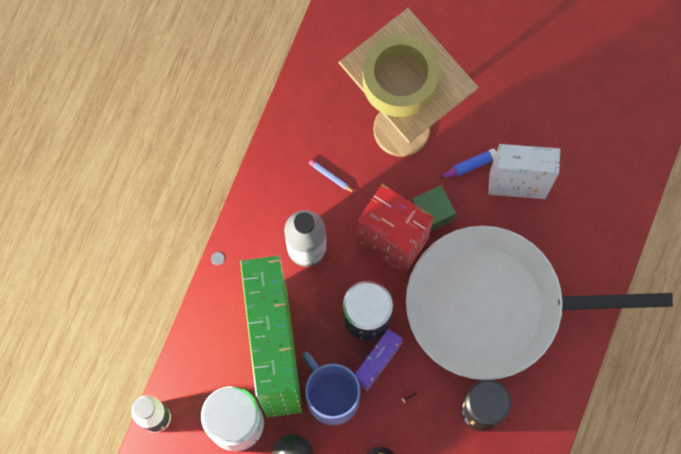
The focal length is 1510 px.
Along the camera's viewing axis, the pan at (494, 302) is 2.36 m out.
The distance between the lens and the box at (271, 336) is 2.07 m.
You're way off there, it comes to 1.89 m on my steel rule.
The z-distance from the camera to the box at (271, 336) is 1.89 m.
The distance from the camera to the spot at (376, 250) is 2.14 m.
